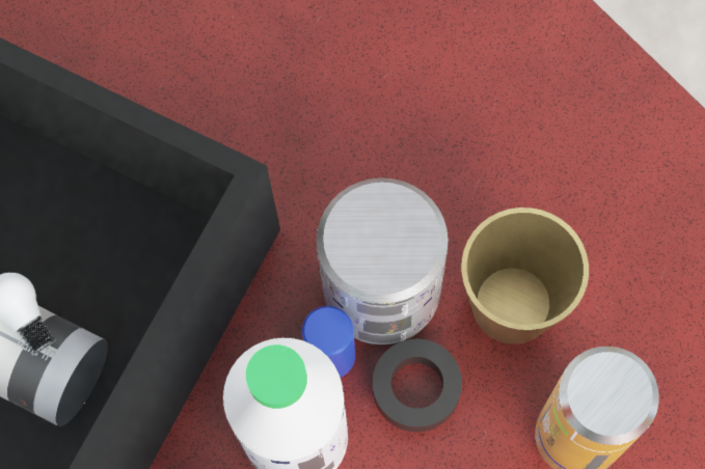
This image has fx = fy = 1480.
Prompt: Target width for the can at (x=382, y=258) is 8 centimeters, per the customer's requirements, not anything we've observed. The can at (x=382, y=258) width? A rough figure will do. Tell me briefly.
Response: Around 7 centimeters across.

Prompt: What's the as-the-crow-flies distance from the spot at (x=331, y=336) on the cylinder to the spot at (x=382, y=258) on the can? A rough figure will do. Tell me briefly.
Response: About 6 centimeters.

